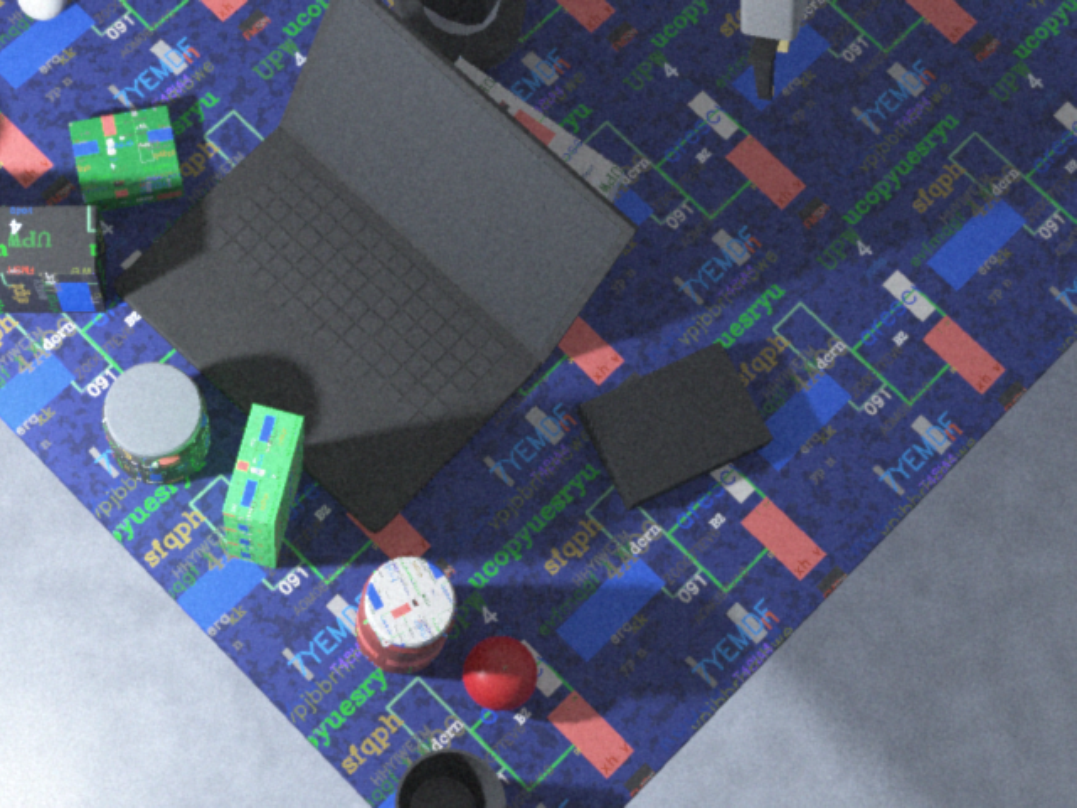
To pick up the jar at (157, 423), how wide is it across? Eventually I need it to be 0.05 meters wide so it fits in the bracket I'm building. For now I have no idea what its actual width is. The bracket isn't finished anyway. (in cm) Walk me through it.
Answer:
Depth ≈ 159.4 cm
Edge pixels: (103, 423), (207, 423)
Apparent size = 207 - 103 = 104 px
Focal length ≈ 1940 px
Real size = depth · apparent size / focal length = 159.4 · 104 / 1940 = 8.5 cm
